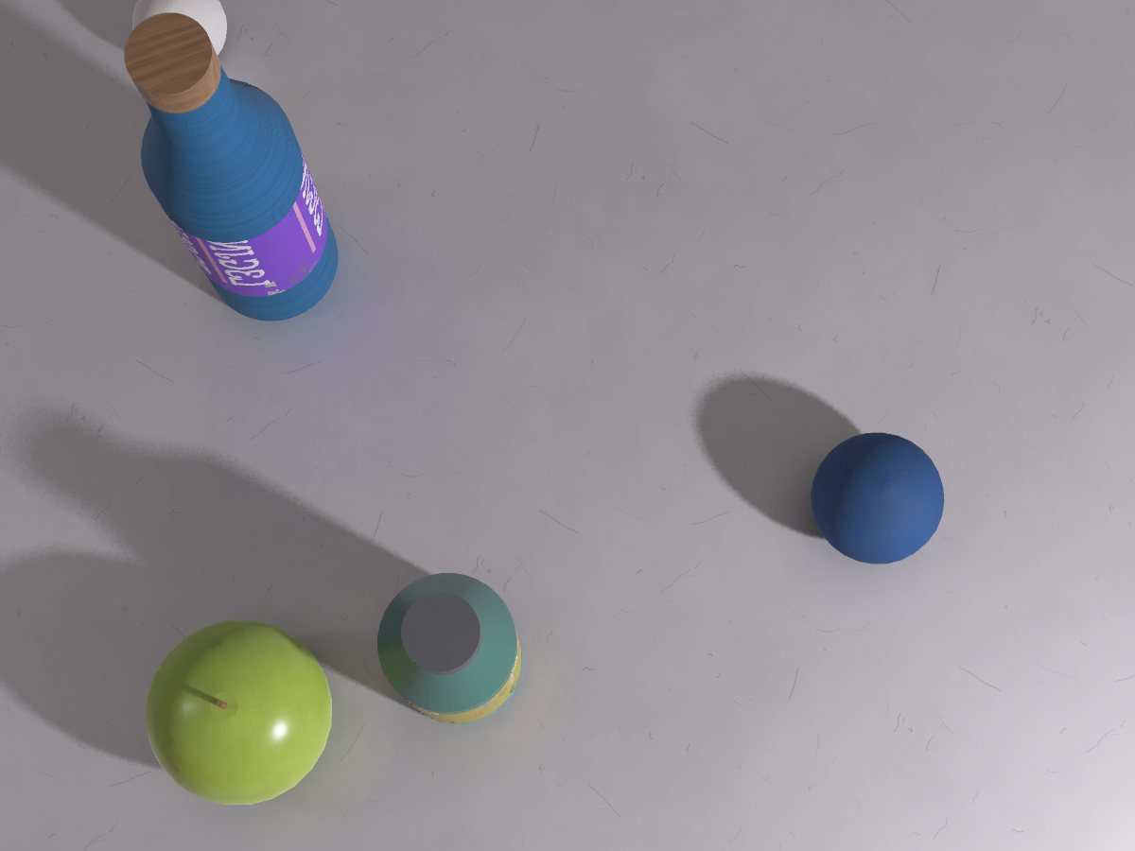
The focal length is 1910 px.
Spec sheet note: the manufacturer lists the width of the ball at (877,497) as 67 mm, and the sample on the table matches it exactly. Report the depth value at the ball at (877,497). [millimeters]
961 mm

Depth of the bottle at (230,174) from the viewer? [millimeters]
864 mm

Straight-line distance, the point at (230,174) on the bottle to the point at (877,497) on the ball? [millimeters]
356 mm

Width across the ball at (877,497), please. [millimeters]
67 mm

